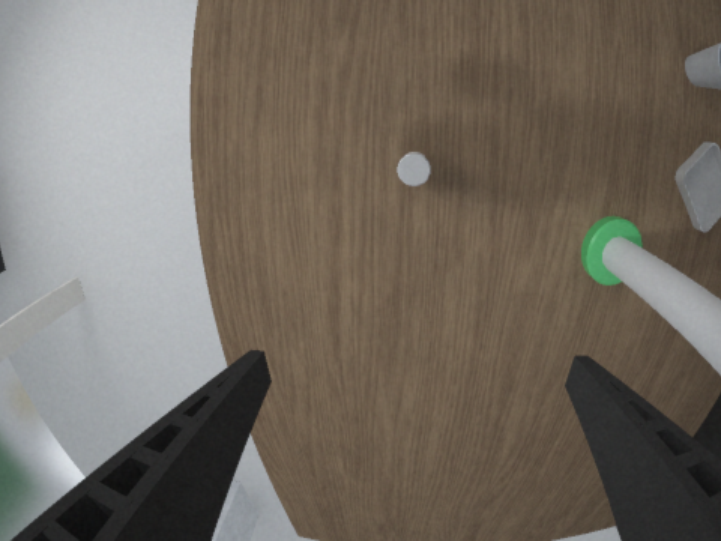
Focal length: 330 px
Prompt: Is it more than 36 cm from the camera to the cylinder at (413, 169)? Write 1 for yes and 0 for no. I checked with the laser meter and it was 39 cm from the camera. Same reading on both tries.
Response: 1

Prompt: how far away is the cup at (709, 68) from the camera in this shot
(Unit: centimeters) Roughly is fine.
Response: 24 cm

